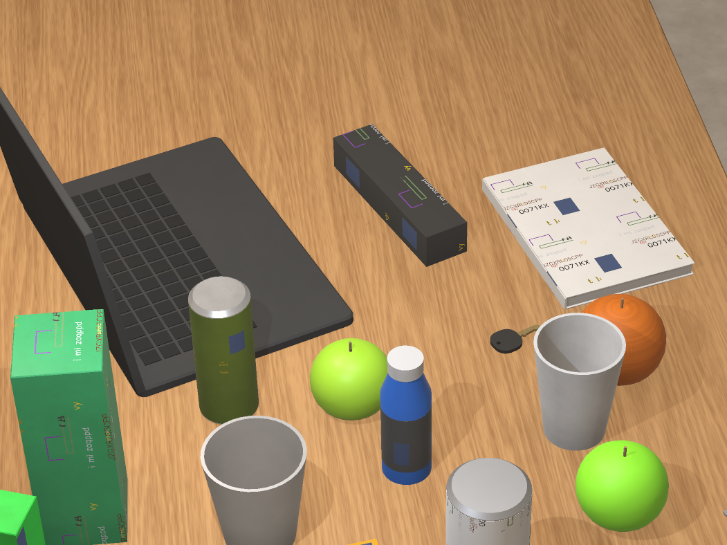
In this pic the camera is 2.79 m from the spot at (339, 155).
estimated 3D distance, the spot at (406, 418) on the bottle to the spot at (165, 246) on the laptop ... 0.53 m
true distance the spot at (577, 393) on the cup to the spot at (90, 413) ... 0.56 m
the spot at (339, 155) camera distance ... 2.79 m
